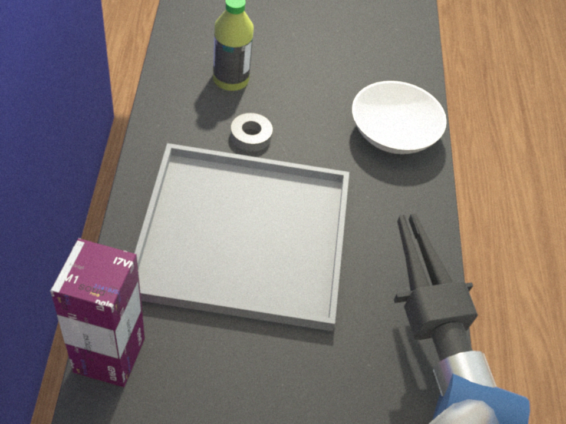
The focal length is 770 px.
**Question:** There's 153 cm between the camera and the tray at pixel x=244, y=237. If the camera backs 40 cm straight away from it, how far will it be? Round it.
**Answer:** 193 cm

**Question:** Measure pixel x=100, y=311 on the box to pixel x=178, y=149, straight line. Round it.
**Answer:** Approx. 58 cm

